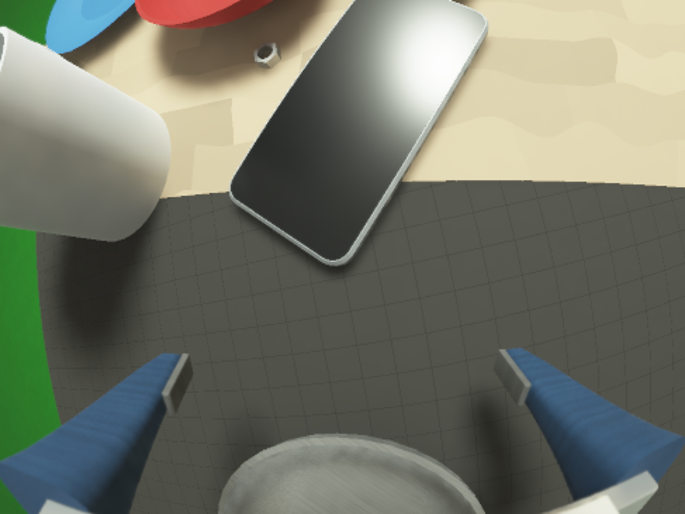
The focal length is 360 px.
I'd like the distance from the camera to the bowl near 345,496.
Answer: 5.8 inches.
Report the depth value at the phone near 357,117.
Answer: 6 inches.
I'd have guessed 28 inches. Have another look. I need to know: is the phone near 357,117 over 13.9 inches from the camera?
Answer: No.
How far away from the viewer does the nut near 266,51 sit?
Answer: 6.8 inches.
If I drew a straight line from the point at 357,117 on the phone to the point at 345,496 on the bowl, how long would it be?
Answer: 6.9 inches.
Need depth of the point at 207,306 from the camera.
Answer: 6.8 inches.
